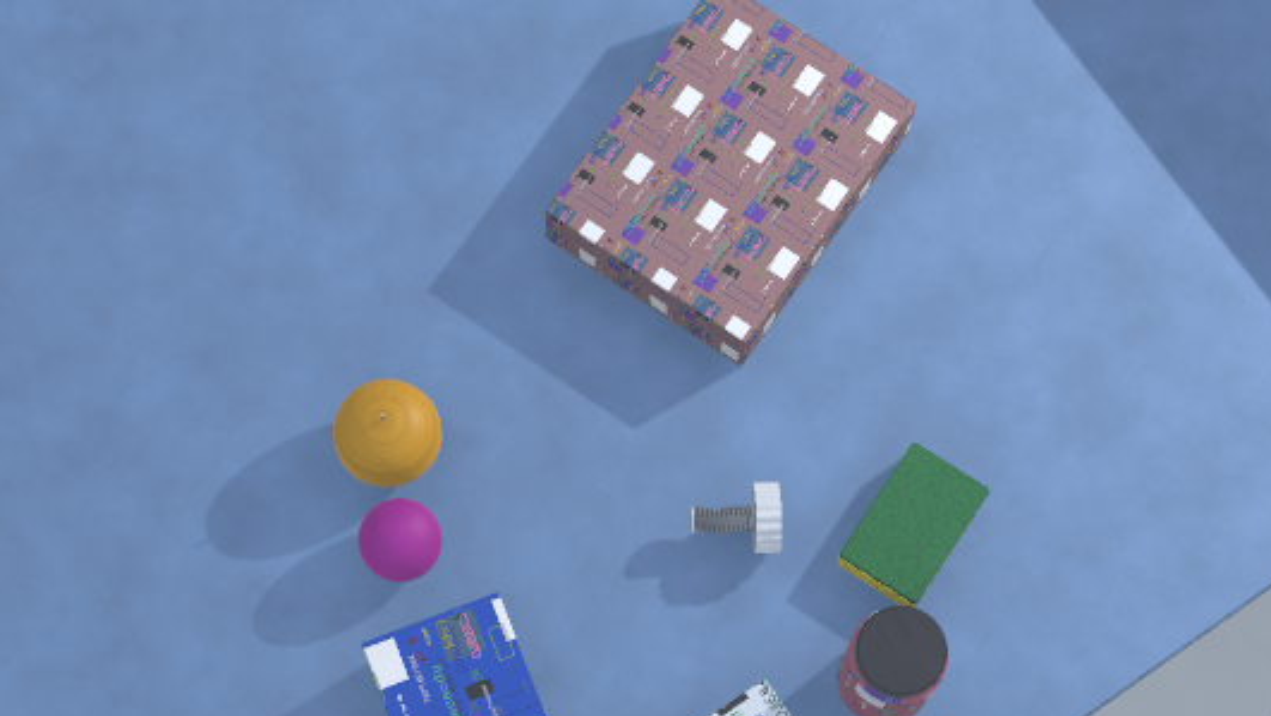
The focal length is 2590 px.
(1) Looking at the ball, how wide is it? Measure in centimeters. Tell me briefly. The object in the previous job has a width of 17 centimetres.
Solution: Something like 6 centimetres.
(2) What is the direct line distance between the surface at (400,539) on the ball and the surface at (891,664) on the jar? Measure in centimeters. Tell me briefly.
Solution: Around 33 centimetres.
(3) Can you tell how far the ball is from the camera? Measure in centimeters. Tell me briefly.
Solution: Depth: 171 centimetres.
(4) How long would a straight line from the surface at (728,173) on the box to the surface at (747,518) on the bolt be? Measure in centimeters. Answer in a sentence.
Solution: That's roughly 24 centimetres.
